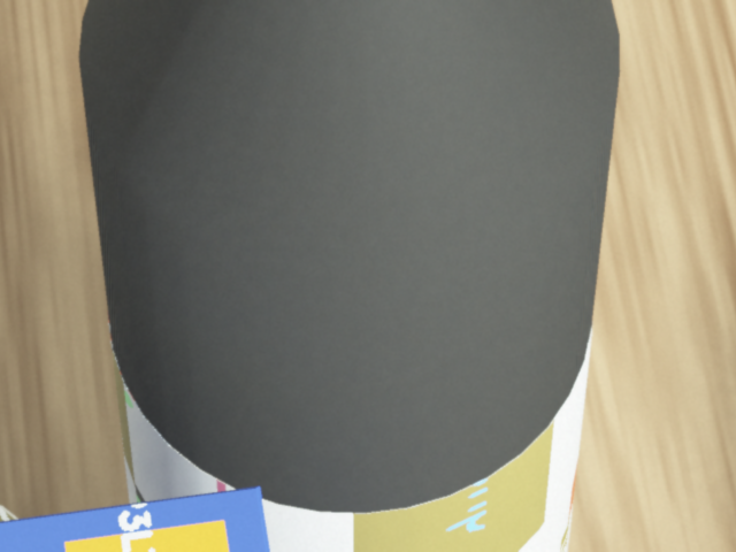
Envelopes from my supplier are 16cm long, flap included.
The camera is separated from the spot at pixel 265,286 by 53.2cm.
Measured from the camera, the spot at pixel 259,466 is 58.2cm away.
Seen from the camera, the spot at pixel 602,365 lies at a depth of 78.8cm.
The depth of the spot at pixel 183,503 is 54.5cm.
